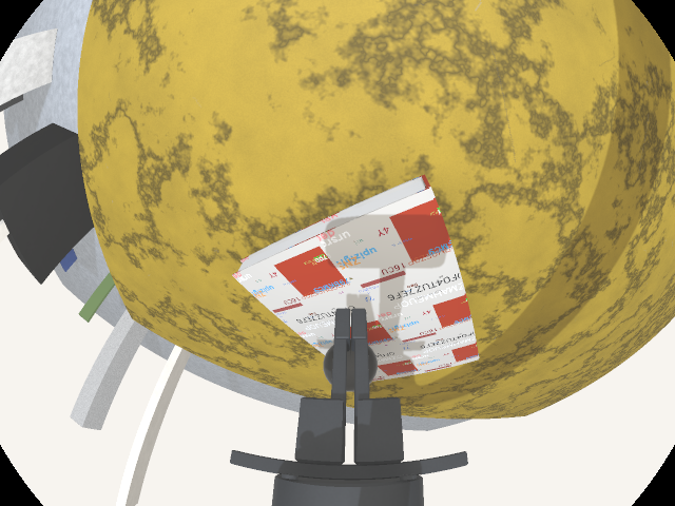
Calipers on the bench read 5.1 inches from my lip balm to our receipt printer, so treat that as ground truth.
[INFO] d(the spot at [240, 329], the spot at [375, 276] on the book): 7 inches
